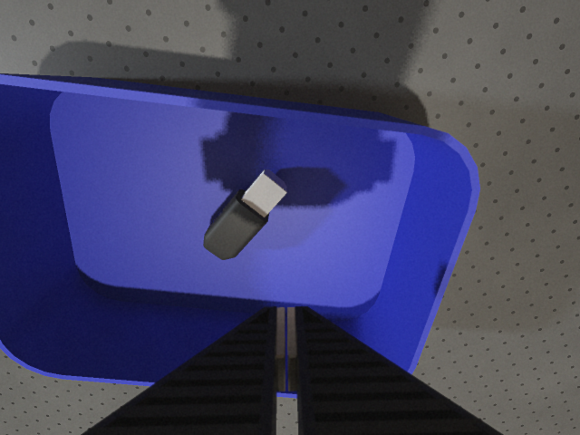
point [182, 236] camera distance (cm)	16.6
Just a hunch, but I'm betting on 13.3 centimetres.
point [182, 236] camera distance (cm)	16.6
